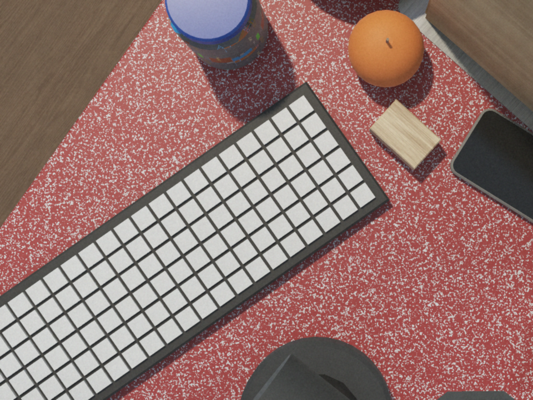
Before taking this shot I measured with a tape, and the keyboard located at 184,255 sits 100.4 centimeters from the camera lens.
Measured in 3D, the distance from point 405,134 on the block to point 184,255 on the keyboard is 28 centimeters.
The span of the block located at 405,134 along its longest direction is 6.7 centimeters.
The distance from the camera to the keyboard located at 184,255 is 100.4 centimeters.
